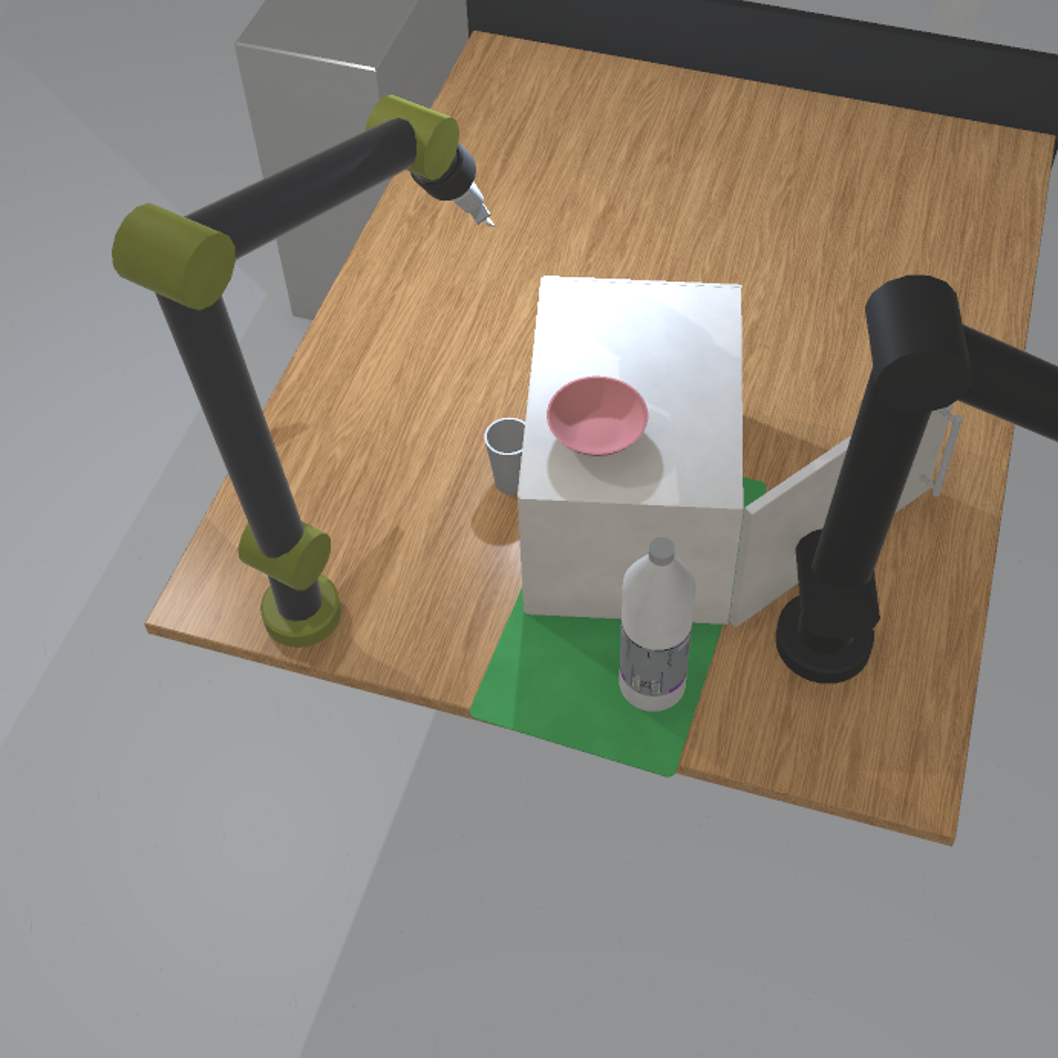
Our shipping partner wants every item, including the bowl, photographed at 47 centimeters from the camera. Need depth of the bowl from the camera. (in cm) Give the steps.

True size ≈ 12.6 cm
Edges: (547, 416), (646, 416)
Apparent size = 646 − 547 = 99 px
Focal length ≈ 1510 px
Depth = focal length × true size ÷ apparent size = 1510 × 12.6 ÷ 99 = 192.2 cm
